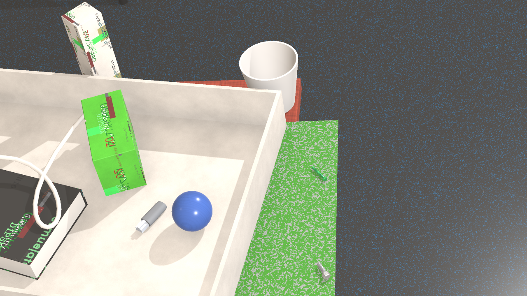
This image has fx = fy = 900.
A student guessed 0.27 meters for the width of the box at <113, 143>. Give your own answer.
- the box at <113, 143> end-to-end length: 0.15 meters
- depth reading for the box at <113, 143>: 1.3 meters
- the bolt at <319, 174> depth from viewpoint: 1.31 meters
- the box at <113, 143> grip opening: 0.07 meters
